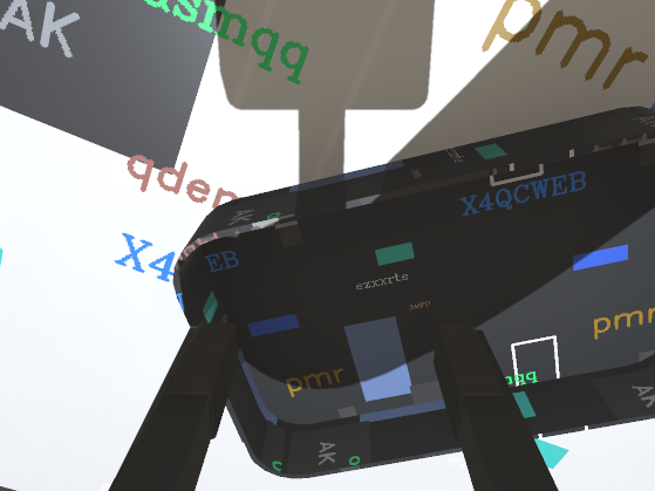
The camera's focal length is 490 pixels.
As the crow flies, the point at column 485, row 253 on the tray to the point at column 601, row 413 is 83 millimetres.
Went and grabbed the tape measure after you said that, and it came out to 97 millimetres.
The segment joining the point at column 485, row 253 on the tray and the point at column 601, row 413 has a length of 97 millimetres.
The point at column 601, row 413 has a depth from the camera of 234 millimetres.
